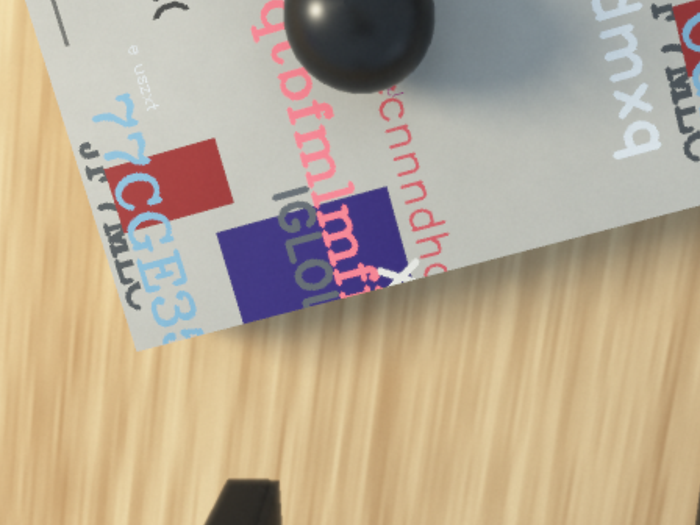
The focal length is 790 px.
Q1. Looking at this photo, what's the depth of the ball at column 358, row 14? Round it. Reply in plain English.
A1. The ball at column 358, row 14 sits 20 centimetres from the camera.

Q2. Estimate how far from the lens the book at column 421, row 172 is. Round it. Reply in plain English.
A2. The range from the camera to the book at column 421, row 172 is 25 centimetres.

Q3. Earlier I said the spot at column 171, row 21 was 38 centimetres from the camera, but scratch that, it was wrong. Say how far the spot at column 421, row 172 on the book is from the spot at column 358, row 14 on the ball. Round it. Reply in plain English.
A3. The spot at column 421, row 172 on the book and the spot at column 358, row 14 on the ball are 6 centimetres apart.

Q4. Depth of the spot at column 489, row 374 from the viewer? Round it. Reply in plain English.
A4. The scene depth at the spot at column 489, row 374 is 29 centimetres.

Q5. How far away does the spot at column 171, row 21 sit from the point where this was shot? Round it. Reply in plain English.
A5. The z-distance from the camera to the spot at column 171, row 21 is 25 centimetres.

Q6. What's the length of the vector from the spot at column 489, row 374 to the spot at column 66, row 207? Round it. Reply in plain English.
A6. Measured point to point, the spot at column 489, row 374 and the spot at column 66, row 207 are 17 centimetres apart.

